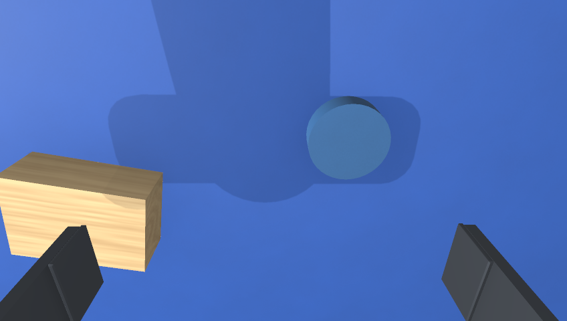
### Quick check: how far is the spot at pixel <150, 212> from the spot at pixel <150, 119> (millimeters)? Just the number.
51

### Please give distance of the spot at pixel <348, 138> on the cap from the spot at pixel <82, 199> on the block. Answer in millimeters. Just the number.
139

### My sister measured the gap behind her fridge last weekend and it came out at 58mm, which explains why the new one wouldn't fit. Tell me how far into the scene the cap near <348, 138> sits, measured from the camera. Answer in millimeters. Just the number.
171

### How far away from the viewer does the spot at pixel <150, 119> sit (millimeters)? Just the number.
180

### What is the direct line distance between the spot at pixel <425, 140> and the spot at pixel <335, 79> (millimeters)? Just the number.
64

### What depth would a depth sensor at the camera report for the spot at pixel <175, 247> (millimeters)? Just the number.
221

